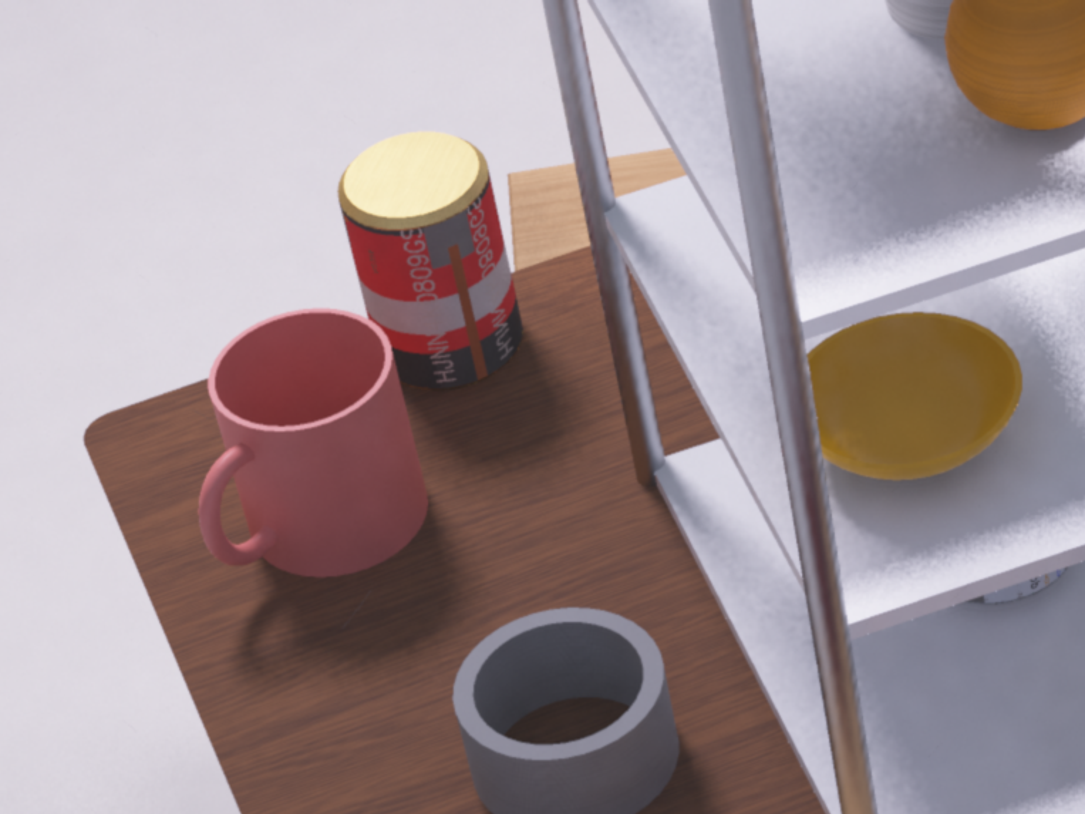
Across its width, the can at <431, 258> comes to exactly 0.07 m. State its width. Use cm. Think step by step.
Actual size = 7.0 cm (given)
There's nothing to calculate: the width is 7.0 cm.
